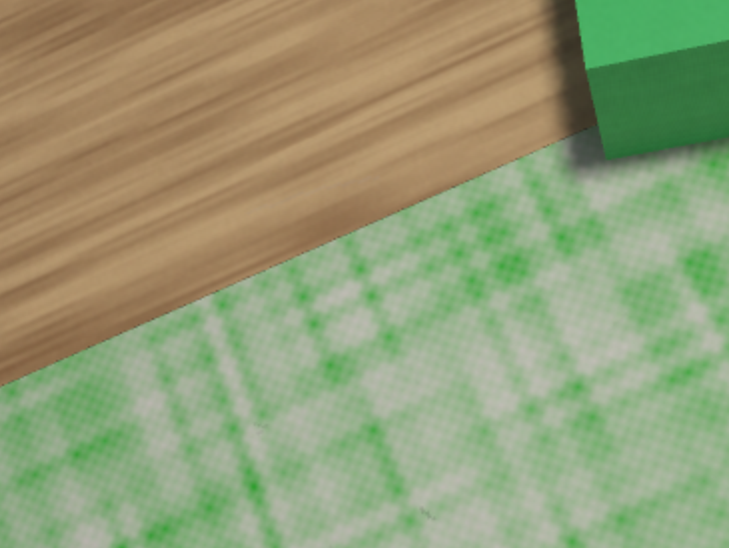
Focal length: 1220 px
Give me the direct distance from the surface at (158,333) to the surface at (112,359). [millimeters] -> Roughly 9 mm.
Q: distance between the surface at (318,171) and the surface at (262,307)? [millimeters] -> Roughly 25 mm in a straight line.
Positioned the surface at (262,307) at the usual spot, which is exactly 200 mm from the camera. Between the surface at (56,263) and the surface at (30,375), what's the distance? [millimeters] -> 20 mm
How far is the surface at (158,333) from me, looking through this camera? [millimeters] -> 204 mm from the camera.
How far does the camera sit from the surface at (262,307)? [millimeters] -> It's 200 mm away.
